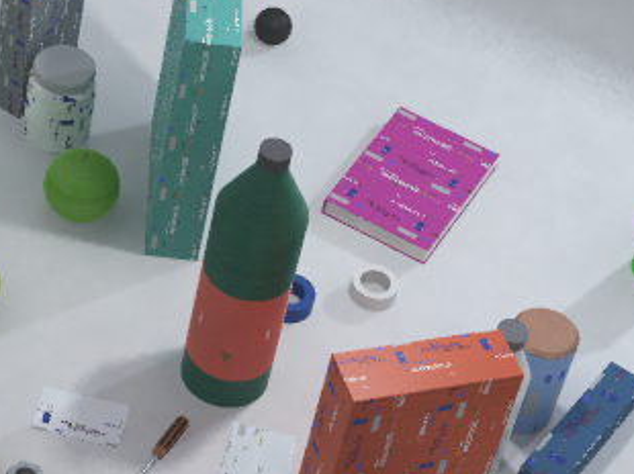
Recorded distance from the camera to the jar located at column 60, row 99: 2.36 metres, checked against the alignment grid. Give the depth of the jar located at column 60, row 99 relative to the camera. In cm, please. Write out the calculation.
Depth = 236.0 cm, as given
So the depth is 236.0 cm.
